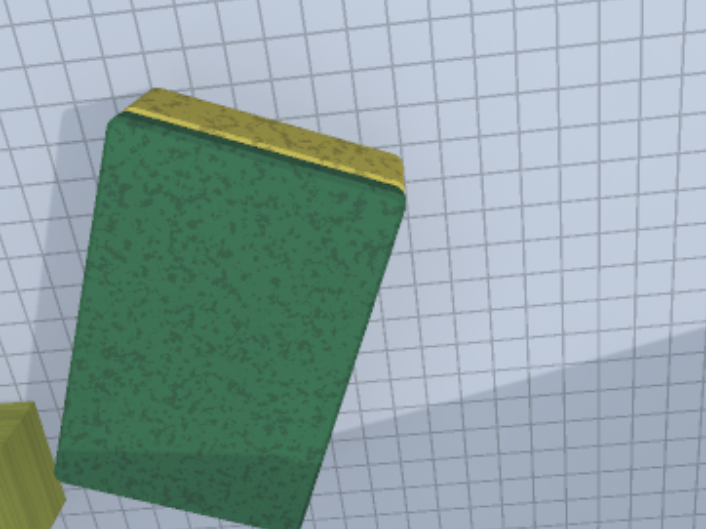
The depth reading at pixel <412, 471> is 203 mm.
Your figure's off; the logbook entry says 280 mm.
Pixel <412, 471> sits 280 mm from the camera.
